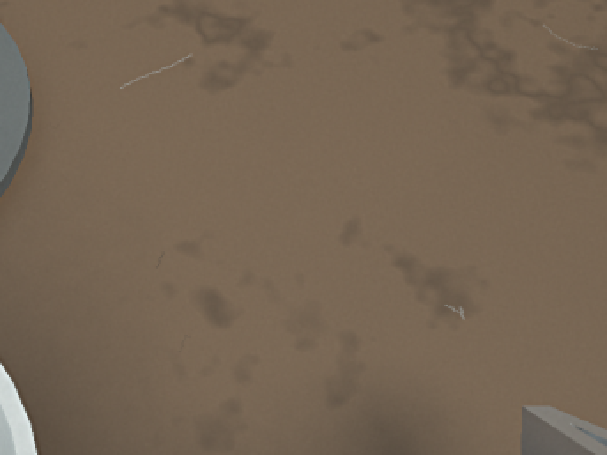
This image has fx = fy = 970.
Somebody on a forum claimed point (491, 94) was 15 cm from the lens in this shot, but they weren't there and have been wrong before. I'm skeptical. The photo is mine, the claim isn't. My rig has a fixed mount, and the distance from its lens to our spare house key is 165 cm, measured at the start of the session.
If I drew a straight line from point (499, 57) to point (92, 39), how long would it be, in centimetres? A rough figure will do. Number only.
9
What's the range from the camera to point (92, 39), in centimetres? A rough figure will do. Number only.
23
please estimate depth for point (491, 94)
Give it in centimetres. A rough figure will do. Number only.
22
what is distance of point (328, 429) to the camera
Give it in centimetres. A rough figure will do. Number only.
18
